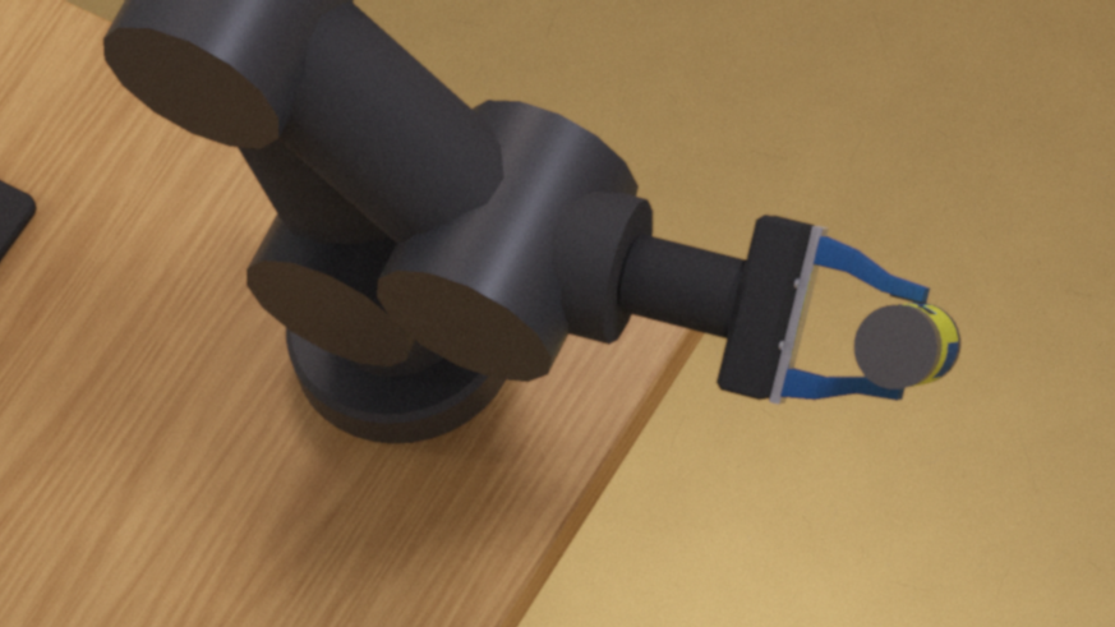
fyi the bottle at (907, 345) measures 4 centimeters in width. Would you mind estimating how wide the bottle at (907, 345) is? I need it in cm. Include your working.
Physical size ≈ 4.0 cm, as given
No estimate is needed, so the answer is 4.0 cm.
